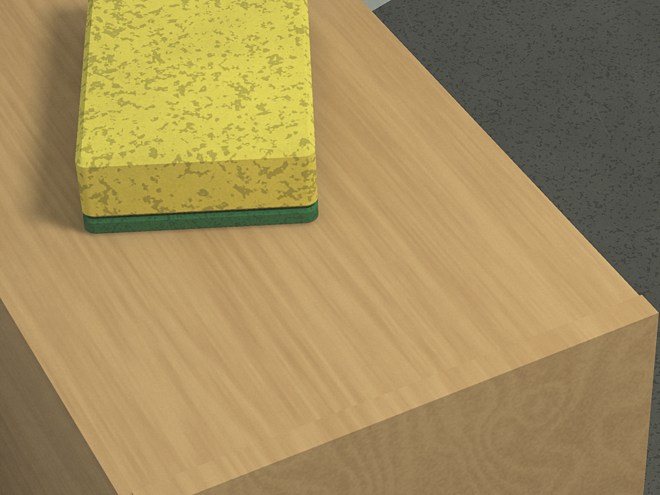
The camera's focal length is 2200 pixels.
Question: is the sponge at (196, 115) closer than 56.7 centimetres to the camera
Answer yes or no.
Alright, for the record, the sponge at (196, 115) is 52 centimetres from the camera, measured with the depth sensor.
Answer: yes

